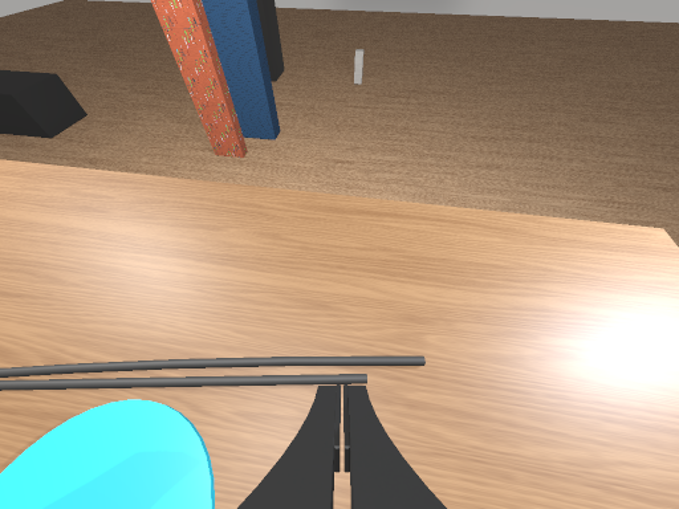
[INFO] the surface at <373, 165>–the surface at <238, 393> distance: 1.329 m
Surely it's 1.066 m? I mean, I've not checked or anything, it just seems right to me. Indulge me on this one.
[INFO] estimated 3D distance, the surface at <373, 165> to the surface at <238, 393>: 1.329 m
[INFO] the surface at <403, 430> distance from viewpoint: 0.129 m
